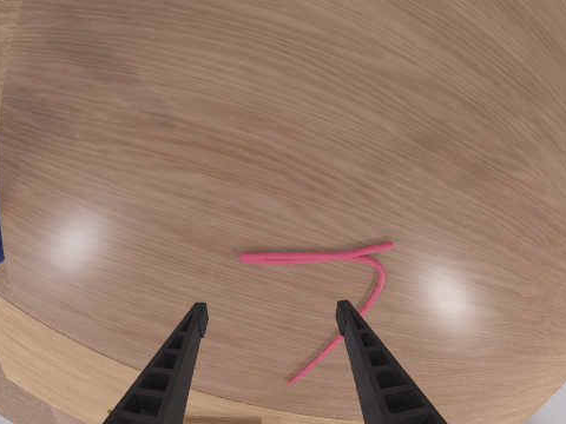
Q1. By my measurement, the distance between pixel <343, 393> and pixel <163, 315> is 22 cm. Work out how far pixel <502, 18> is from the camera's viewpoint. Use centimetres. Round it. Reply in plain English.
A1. It's 15 cm away.

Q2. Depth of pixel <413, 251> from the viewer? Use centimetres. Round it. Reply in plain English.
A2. Depth: 22 cm.

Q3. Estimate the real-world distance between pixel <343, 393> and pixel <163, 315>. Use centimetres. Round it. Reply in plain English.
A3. According to the information above, 22 cm.

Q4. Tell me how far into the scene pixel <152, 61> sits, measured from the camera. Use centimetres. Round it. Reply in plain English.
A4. That's 16 cm.

